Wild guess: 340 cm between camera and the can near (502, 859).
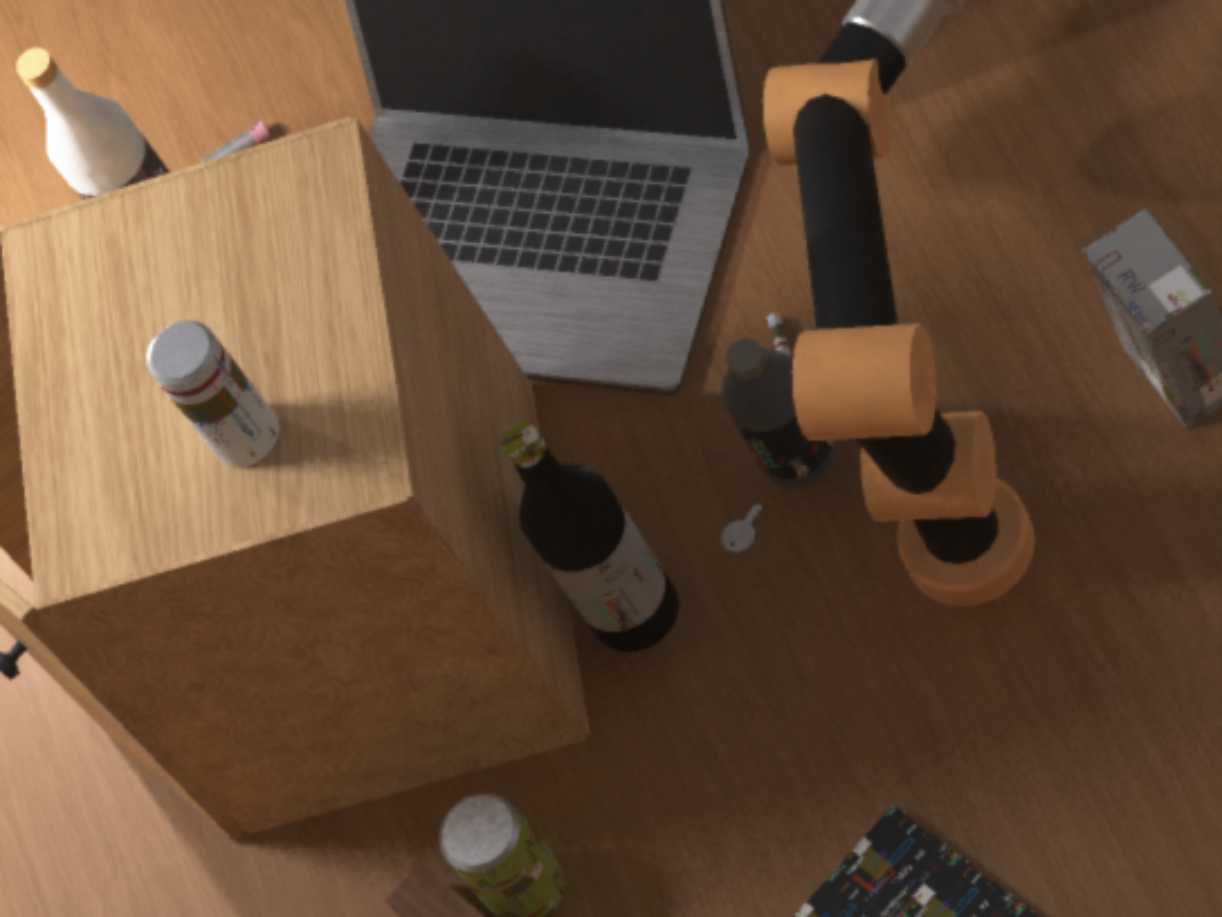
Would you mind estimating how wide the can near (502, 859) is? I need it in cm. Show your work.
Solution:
Depth ≈ 330.0 cm
Edge pixels: (470, 887), (533, 832)
Size in pixels = √((533 − 470)² + (887 − 832)²) = 84 px
Focal length ≈ 4260 px
Actual size = depth × size in pixels ÷ focal length = 330.0 × 84 ÷ 4260 = 6.5 cm
